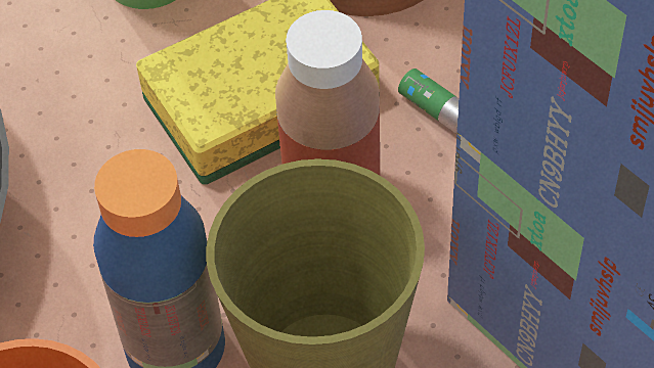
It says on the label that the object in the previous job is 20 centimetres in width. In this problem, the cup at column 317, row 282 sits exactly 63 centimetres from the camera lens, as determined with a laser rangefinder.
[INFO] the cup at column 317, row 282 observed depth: 63 centimetres
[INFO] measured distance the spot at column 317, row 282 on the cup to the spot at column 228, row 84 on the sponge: 11.4 centimetres
